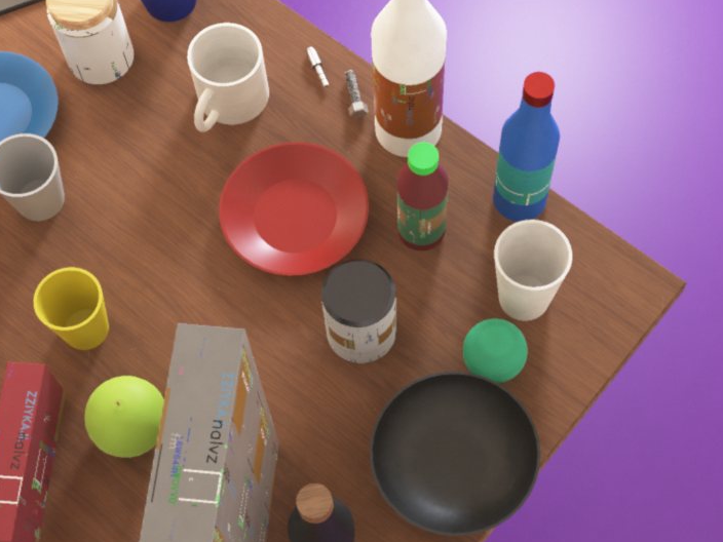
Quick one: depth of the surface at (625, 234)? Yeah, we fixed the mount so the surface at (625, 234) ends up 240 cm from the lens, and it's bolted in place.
240 cm
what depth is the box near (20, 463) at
130.4 cm
